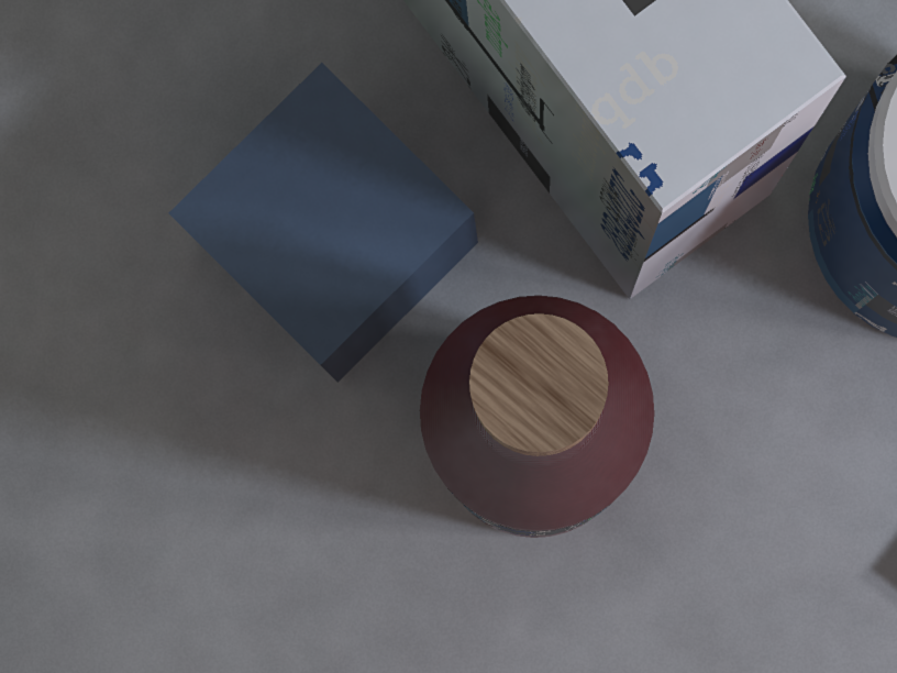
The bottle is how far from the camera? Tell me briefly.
Maybe 51 cm.

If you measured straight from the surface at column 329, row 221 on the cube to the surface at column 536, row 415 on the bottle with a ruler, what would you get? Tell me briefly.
Straight line: 19.1 cm.

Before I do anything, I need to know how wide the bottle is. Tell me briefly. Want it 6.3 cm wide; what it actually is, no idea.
I'd say 5.9 cm.

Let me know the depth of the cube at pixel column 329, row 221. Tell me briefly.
68.3 cm, roughly.

